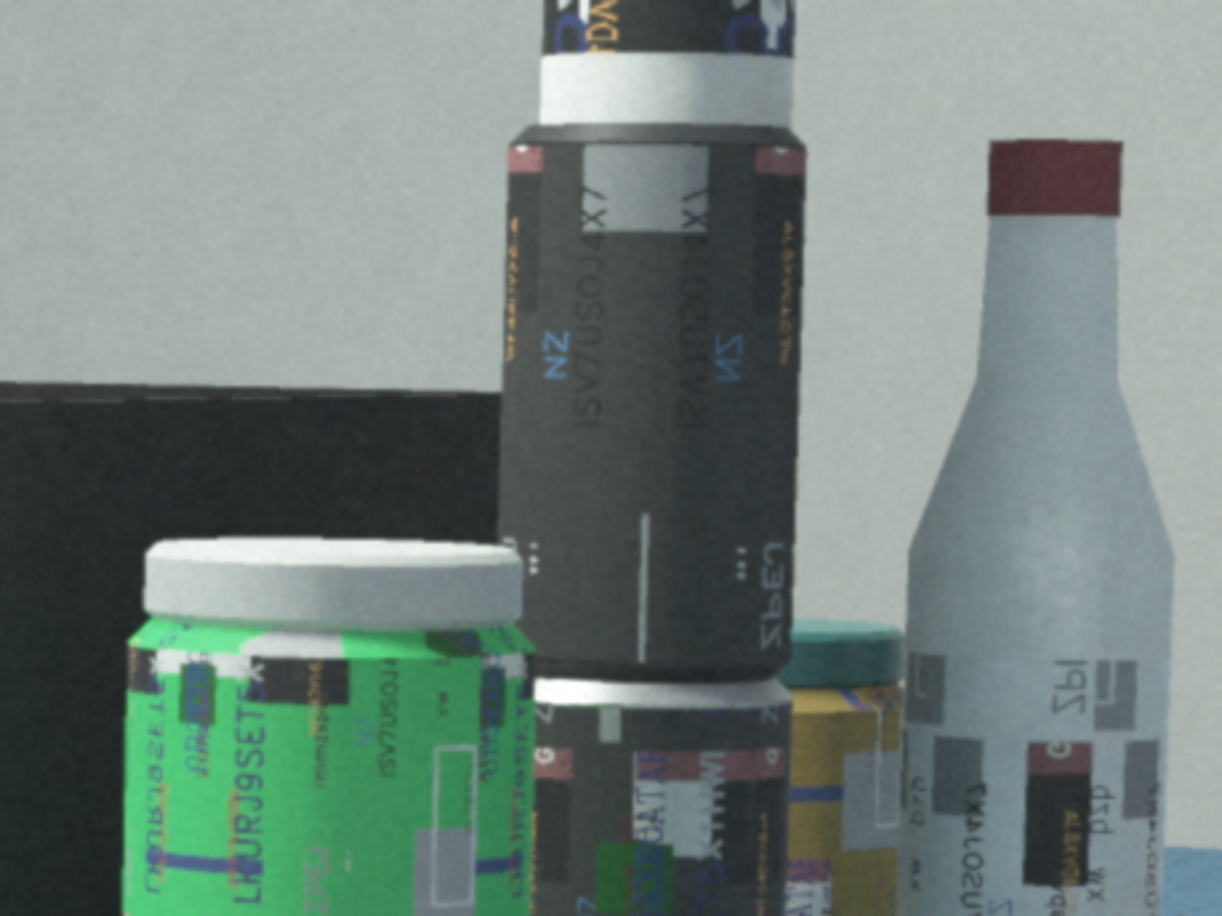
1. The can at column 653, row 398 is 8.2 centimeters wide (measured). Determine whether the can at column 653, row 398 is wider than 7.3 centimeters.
yes
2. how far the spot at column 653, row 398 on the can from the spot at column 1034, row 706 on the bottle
14.8 centimeters
